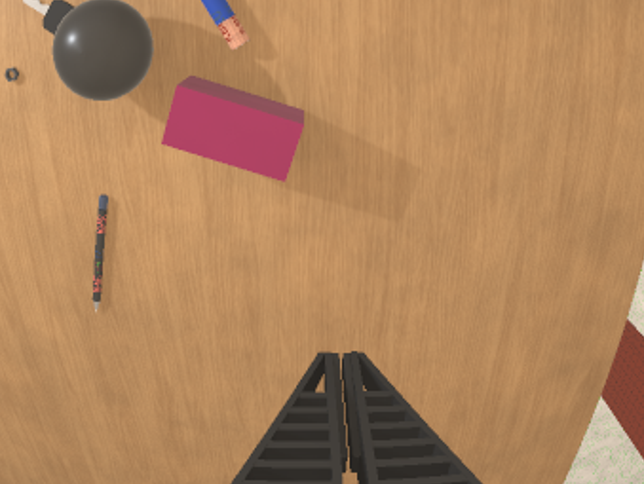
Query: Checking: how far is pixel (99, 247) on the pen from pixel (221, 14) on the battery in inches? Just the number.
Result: 8
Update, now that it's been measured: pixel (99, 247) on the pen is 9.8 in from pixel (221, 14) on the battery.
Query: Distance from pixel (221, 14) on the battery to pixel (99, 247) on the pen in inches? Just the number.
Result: 9.8
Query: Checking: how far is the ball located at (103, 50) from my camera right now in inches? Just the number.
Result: 12.9
